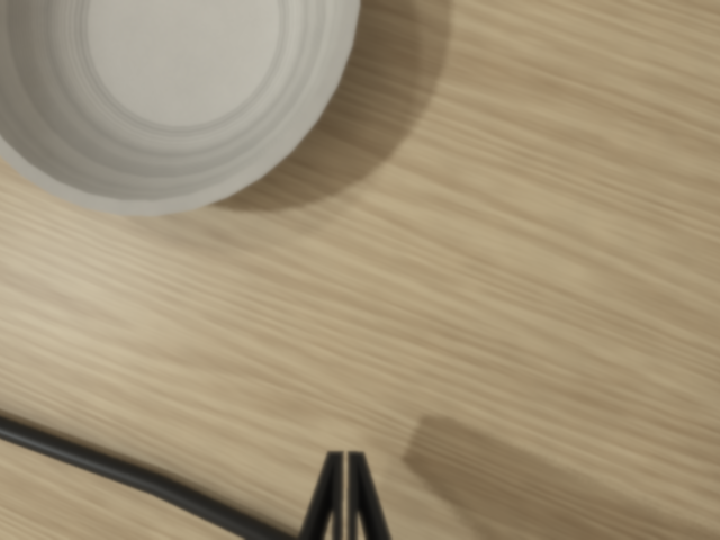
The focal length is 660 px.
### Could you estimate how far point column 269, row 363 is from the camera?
15.3 cm

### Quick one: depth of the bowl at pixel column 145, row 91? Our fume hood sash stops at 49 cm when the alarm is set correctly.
15 cm

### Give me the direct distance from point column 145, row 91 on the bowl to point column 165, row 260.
3.9 cm

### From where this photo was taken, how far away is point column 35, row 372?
16.2 cm

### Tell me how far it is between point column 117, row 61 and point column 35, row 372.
7.7 cm

